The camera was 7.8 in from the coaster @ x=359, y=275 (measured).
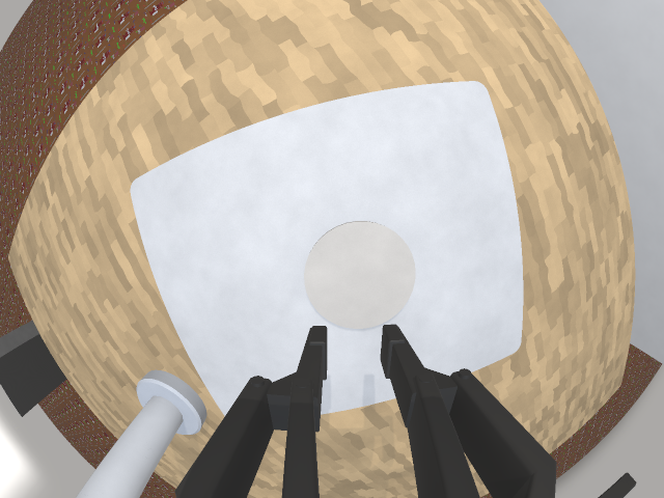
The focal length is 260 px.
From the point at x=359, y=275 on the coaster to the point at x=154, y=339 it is 8.8 in.
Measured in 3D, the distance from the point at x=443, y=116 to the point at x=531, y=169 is 4 in.
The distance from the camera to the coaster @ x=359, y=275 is 7.8 in.
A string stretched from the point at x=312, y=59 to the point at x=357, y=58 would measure 1.4 in.
